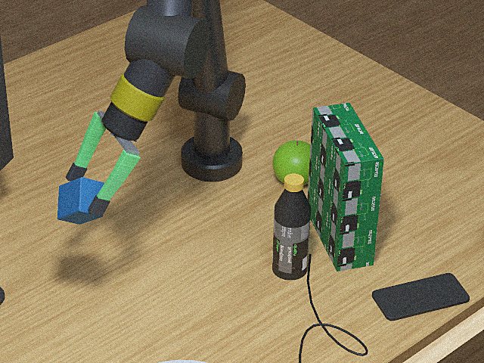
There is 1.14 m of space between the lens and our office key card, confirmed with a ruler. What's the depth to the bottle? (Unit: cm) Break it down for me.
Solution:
Actual span ≈ 5.5 cm
Edge pixels: (274, 226), (309, 227)
Apparent span = √((309 - 274)² + (227 - 226)²) = 35 px
Focal length ≈ 1320 px
Distance from the camera = focal length × actual span / apparent span = 1320 × 5.5 / 35 = 207.4 cm
